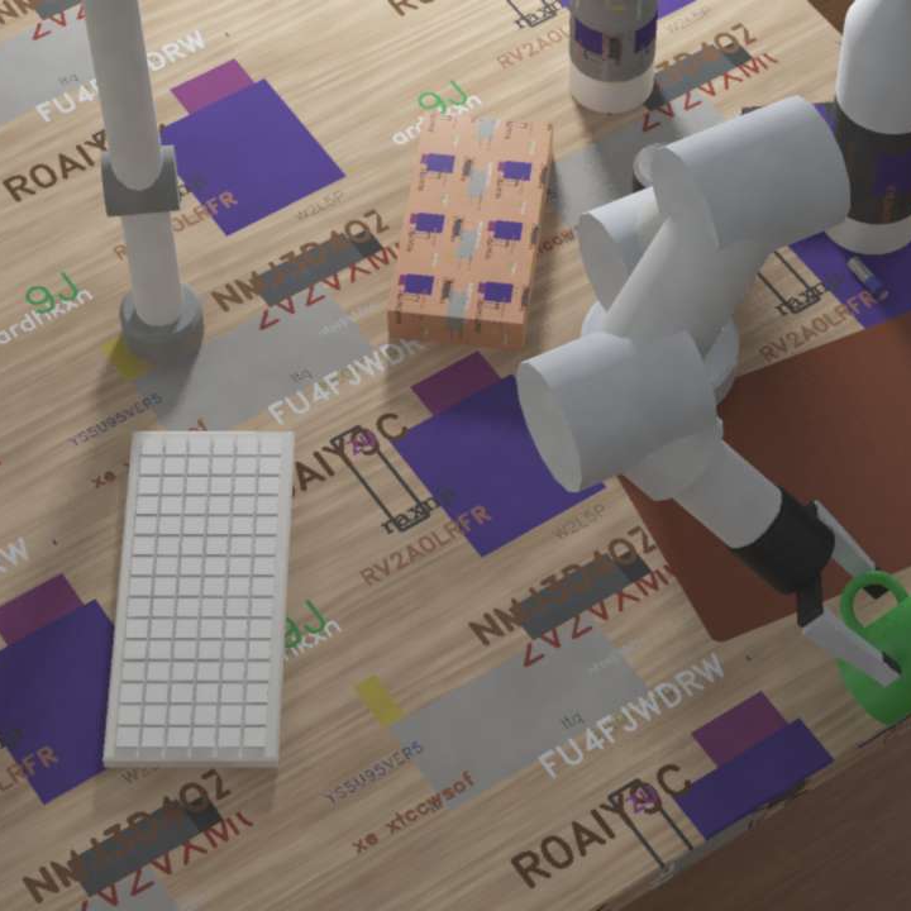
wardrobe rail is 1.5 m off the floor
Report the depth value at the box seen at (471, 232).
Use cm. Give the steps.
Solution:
Actual span ≈ 11.4 cm
Edges: (404, 221), (538, 241)
Span in pixels = √((538 − 404)² + (241 − 221)²) = 135 px
Focal length ≈ 2900 px
Depth = focal length × actual span / span in pixels = 2900 × 11.4 / 135 = 244.9 cm
